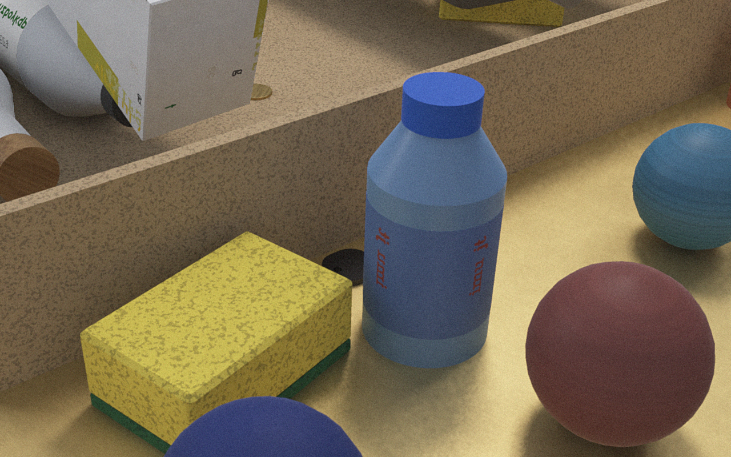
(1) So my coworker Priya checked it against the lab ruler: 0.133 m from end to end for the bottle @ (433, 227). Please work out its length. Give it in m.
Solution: 0.133 m.
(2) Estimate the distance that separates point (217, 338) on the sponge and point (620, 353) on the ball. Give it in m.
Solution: 0.157 m.
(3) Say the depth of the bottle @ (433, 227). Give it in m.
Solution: 0.393 m.
